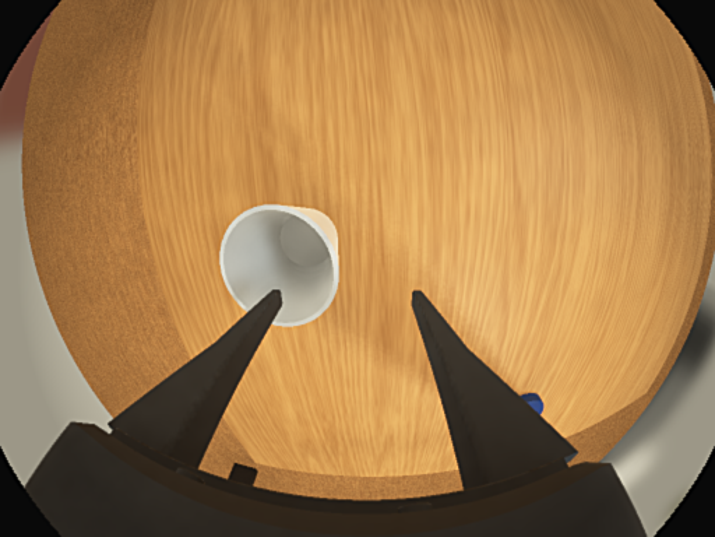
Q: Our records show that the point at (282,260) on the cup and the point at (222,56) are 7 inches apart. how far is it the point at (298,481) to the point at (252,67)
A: It comes to 89.2 inches.
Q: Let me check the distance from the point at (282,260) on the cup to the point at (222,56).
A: I'll go with the given 7 inches.
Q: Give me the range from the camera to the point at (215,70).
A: The camera is 5.1 inches from the point at (215,70).
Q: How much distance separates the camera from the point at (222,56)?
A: The depth is 4.9 inches.
